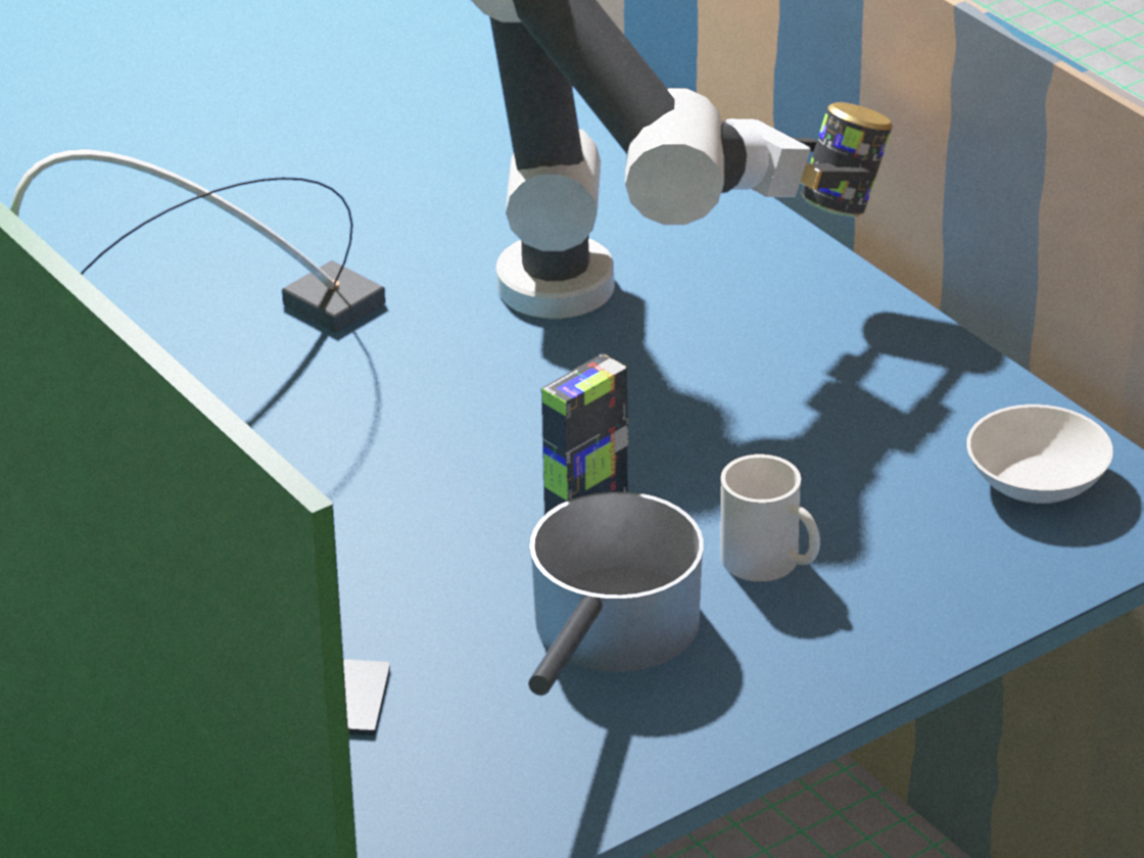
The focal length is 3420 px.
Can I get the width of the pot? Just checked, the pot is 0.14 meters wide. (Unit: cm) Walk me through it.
Actual span ~ 14.0 cm (from the question)
So the width is 14.0 cm.
